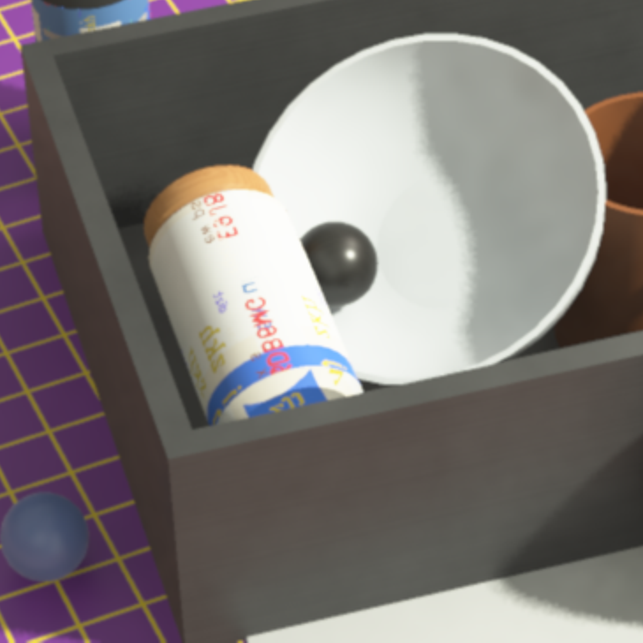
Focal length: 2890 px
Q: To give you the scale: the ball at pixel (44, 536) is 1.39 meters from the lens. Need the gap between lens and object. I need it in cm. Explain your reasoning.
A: Depth = 139.0 cm (from the question)
Answer: 139.0 cm
